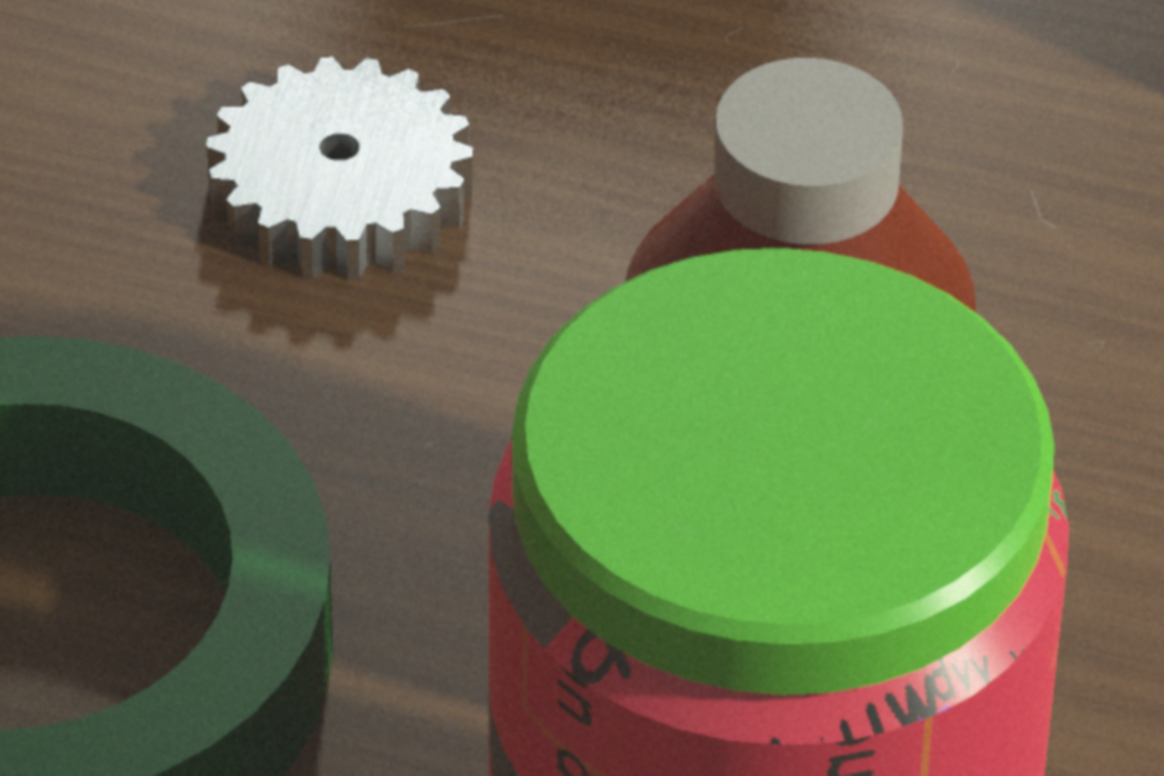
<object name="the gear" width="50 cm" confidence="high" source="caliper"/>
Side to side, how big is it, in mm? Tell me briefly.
I think there's been a mix-up: it looks like 50 mm, not 50 cm.
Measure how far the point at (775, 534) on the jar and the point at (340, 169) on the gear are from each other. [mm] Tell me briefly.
Roughly 262 mm.
